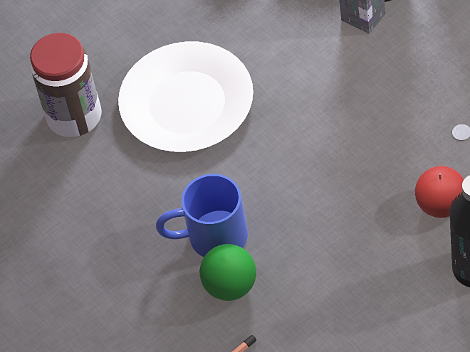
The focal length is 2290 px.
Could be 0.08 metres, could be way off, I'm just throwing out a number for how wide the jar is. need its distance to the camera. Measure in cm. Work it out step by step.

Actual size ~ 7.1 cm
Edges: (38, 92), (92, 76)
Size in the image = sqrt((92 - 38)**2 + (92 - 76)**2) = 56 px
Depth = focal length * actual size / size in the image = 2290 * 7.1 / 56 = 290.3 cm
